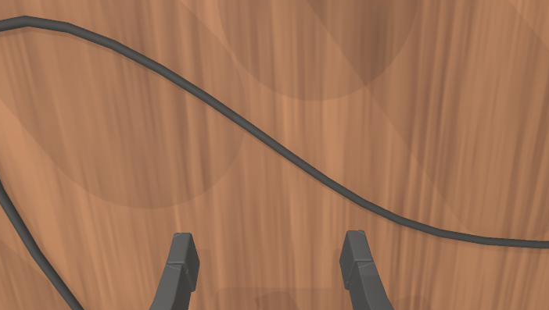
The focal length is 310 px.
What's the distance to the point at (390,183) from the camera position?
Roughly 17.1 cm from the viewpoint.
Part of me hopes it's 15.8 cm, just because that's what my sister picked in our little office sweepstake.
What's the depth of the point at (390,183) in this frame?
Roughly 17.1 cm from the viewpoint.
